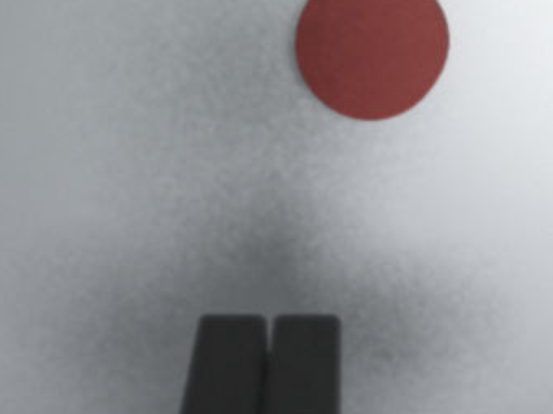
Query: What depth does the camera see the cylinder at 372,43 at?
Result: 21.1 centimeters
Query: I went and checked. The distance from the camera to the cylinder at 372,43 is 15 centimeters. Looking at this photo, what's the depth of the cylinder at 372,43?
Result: 15 centimeters
